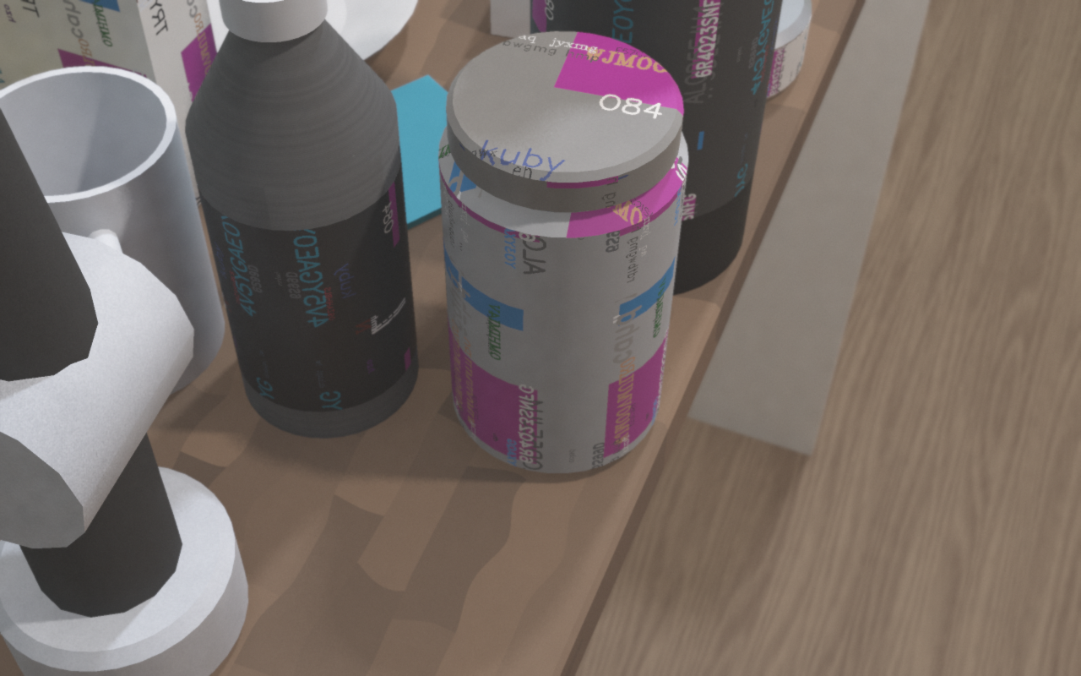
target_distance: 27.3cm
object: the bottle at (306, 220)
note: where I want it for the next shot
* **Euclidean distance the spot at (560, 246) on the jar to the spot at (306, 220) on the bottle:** 7.8cm
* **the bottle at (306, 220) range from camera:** 41cm
